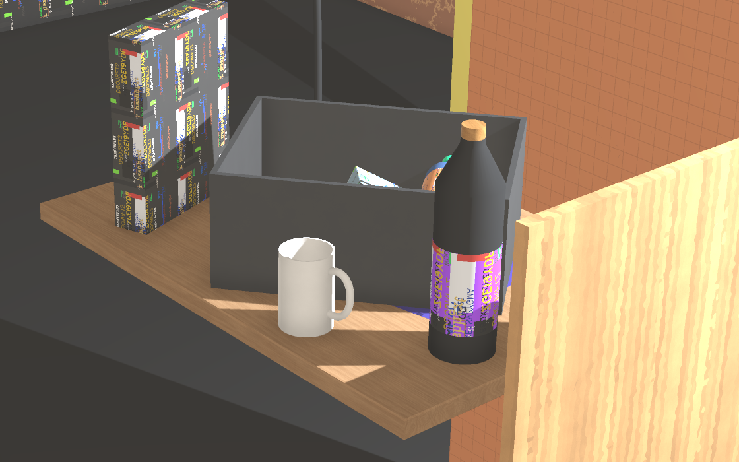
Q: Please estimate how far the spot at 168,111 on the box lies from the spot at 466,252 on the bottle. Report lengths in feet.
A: 1.9 ft
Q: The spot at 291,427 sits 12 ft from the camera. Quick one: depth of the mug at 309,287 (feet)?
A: 7.2 ft
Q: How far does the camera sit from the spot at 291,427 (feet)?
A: 12 ft
